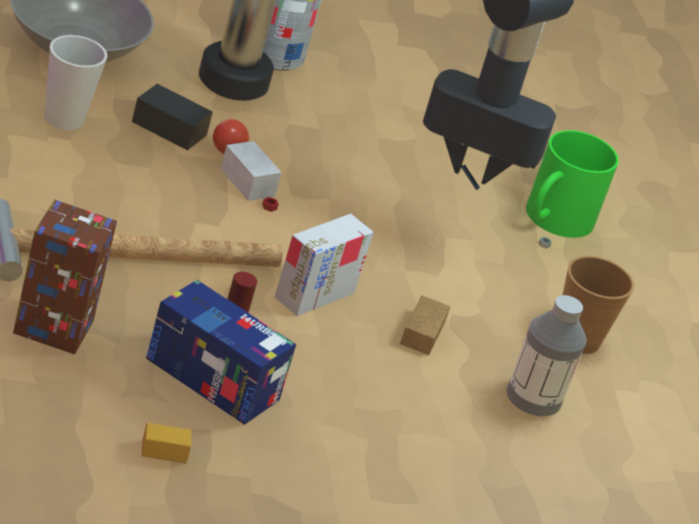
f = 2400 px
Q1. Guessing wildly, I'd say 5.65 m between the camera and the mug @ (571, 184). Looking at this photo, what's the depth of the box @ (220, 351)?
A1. around 2.41 m

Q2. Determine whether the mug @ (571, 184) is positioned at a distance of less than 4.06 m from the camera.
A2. yes

